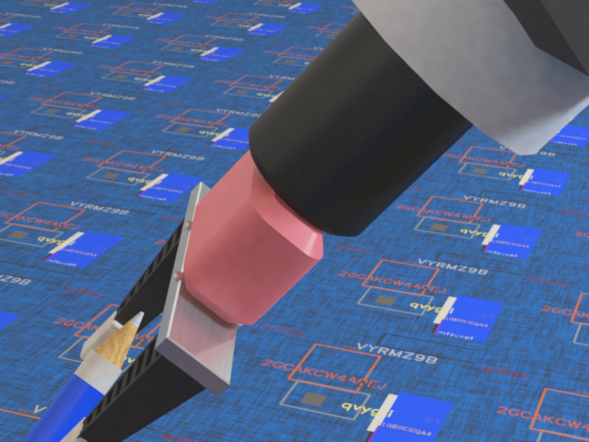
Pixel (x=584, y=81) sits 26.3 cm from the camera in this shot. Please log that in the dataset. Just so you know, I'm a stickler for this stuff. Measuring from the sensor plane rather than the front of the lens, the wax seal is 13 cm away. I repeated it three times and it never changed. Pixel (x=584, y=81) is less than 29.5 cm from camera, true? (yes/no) Yes
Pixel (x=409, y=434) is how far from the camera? 89.2 cm
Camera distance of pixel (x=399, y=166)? 28.2 cm
